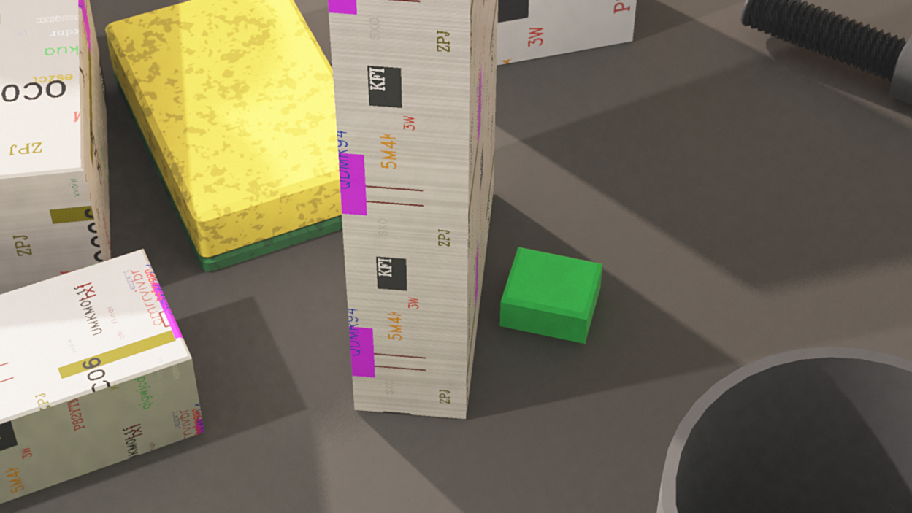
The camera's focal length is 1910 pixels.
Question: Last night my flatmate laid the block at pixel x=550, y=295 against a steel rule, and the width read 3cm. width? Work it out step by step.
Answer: Physical size ~ 3.0 cm (from the question)
Answer: 3.0 cm
